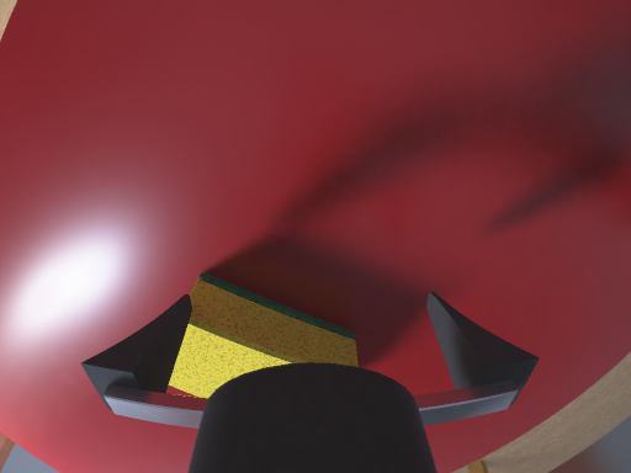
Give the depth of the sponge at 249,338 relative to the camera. 144 mm
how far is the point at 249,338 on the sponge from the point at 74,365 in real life 213 mm
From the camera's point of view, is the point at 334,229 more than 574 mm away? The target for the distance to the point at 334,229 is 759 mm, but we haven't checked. No
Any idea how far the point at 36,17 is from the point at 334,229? 203 mm
